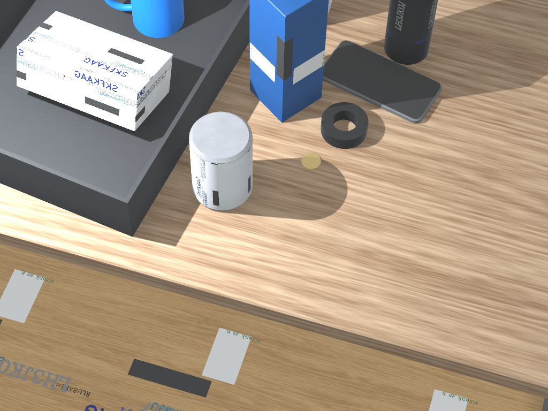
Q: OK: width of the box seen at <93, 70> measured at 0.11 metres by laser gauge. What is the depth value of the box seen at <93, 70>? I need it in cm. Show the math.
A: Real size ≈ 11.0 cm (as stated)
Endpoints: (78, 108), (107, 30)
Size in the image = √((107 - 78)² + (108 - 30)²) = 83 px
Focal length ≈ 1300 px
Depth = focal length × real size / size in the image = 1300 × 11.0 / 83 = 172.3 cm
